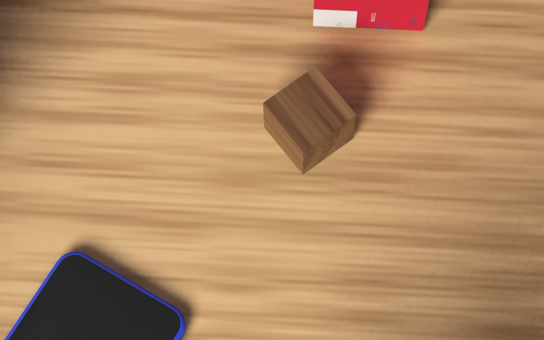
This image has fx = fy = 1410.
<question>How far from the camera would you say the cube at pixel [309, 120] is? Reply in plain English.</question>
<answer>Depth: 65.7 centimeters.</answer>
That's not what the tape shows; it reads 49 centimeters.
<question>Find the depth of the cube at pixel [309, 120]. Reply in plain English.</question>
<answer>It's 49 centimeters away.</answer>
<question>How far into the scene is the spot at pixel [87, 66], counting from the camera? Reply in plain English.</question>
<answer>That's 52.4 centimeters.</answer>
